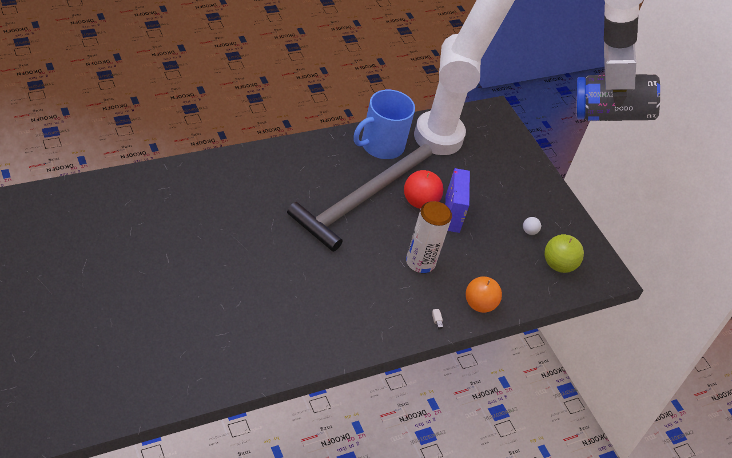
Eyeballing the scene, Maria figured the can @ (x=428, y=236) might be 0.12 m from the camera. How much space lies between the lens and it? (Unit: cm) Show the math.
True span ≈ 5.2 cm
Opposite edges: (413, 232), (443, 242)
Span in the image = √((443 - 413)² + (242 - 232)²) = 32 px
Focal length ≈ 1000 px
Depth = focal length × true span / span in the image = 1000 × 5.2 / 32 = 162.5 cm
